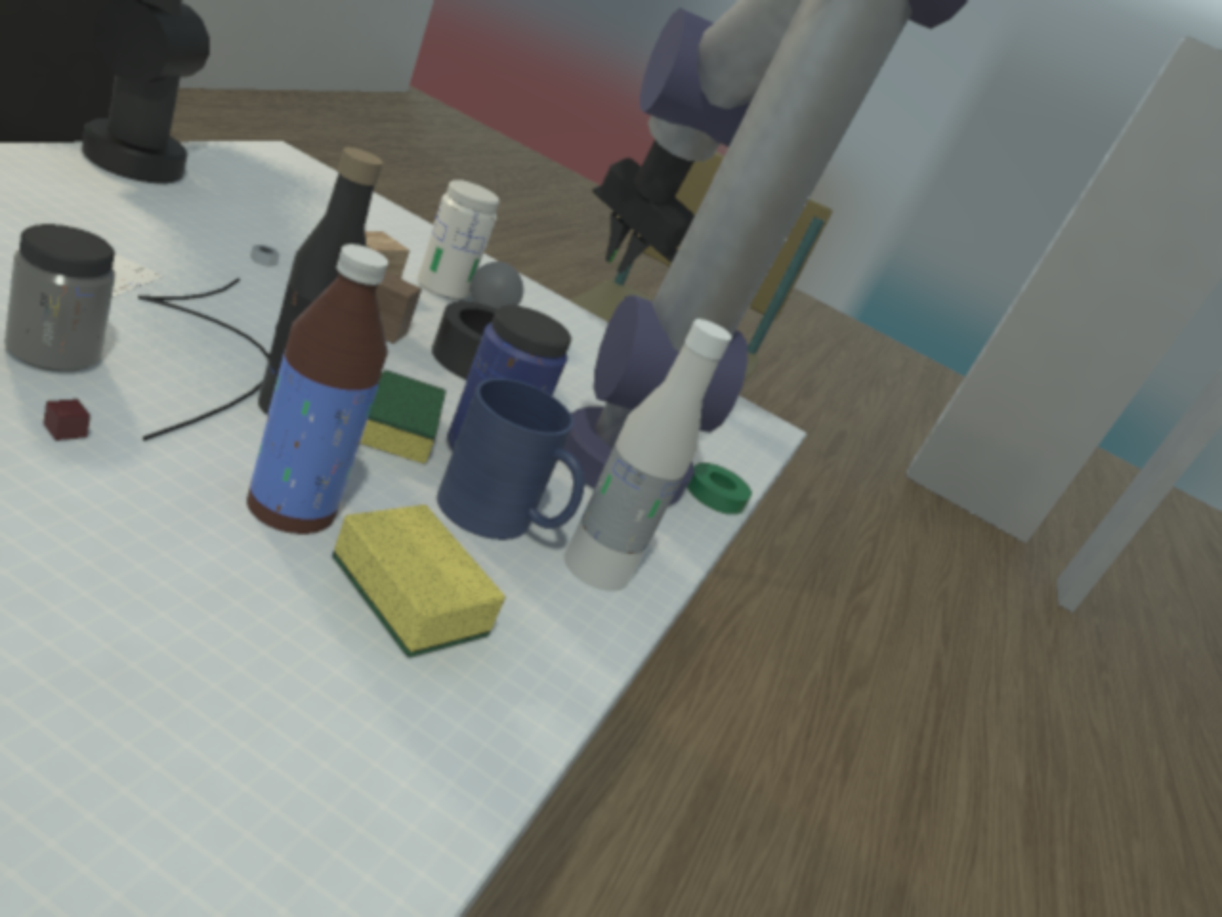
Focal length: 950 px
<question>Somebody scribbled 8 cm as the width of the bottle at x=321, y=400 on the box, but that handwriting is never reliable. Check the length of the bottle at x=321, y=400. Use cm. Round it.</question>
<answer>21 cm</answer>
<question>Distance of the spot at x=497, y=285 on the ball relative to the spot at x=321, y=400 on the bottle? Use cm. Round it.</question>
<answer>54 cm</answer>
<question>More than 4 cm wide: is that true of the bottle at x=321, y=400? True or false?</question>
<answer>True</answer>
